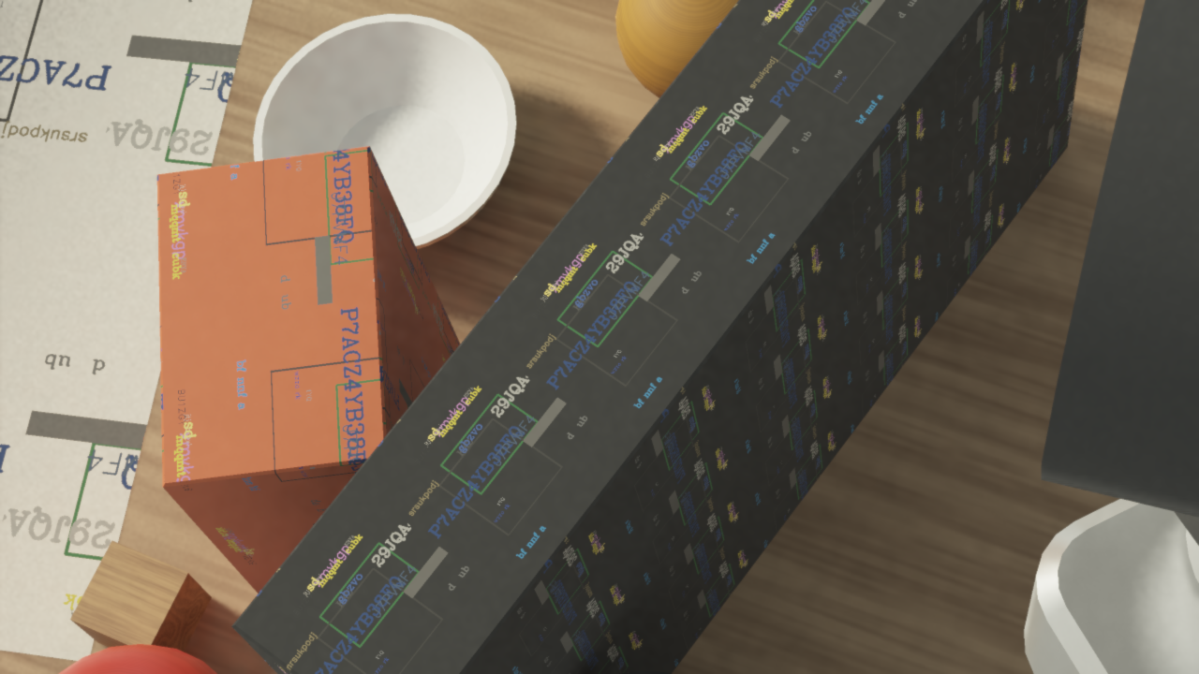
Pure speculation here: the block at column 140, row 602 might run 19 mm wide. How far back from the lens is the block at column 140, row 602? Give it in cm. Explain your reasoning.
Real size ≈ 3.9 cm
Endpoints: (91, 581), (193, 632)
Size in the image = sqrt((193 - 91)^2 + (632 - 581)^2) = 114 px
Focal length ≈ 2410 px
Depth = focal length * real size / size in the image = 2410 * 3.9 / 114 = 82.4 cm
